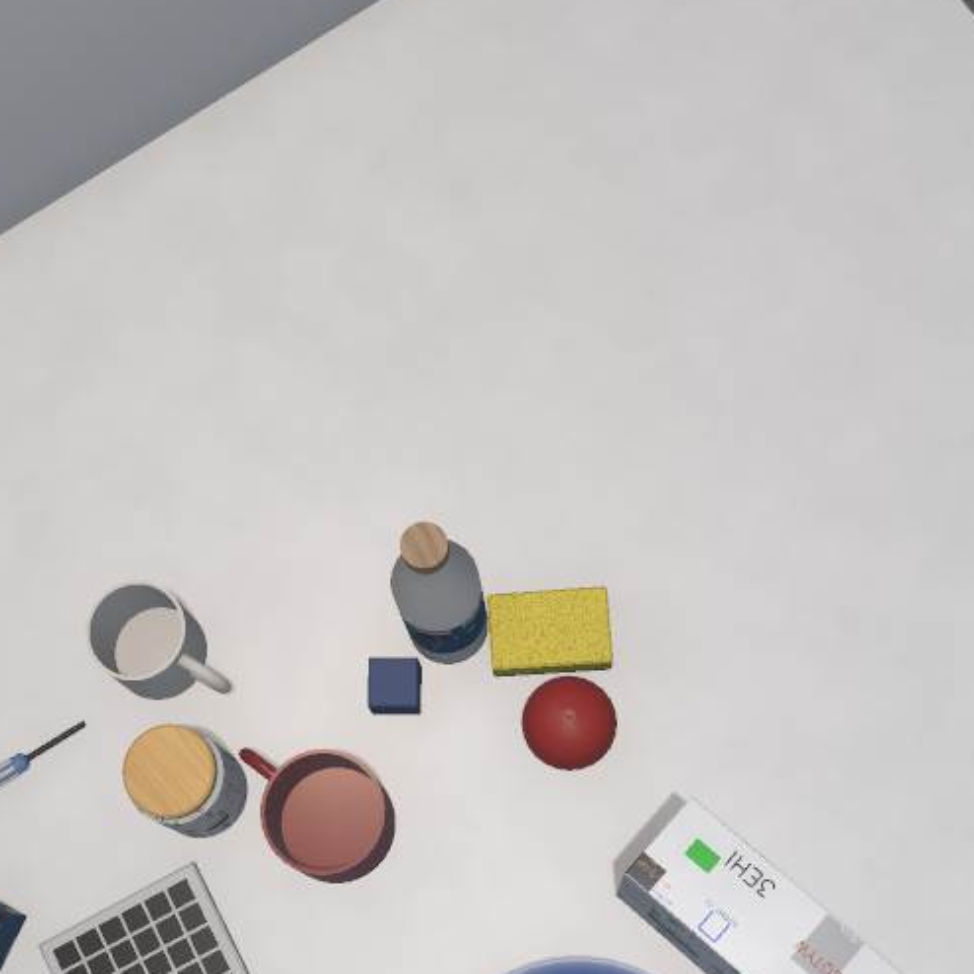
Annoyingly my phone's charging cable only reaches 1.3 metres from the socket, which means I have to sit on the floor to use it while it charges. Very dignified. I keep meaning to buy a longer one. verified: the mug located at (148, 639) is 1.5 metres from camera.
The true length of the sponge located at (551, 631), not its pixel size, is 0.1 metres.
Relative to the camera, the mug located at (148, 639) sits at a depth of 1.5 metres.
